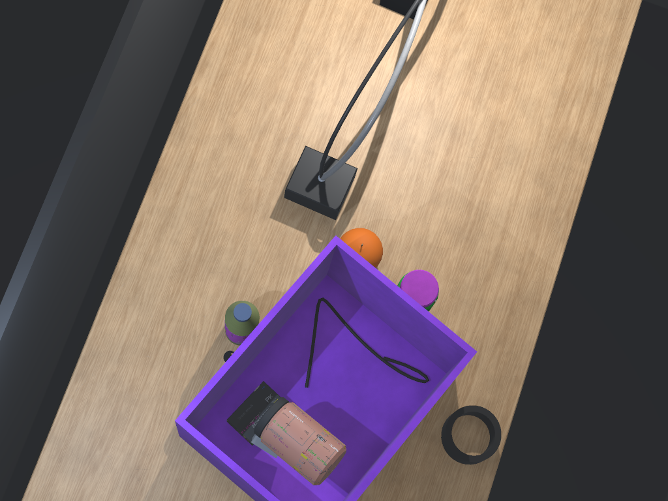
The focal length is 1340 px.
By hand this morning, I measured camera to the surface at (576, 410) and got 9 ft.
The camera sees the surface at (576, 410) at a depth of 9 ft.
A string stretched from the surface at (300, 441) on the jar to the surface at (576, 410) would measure 3 ft.
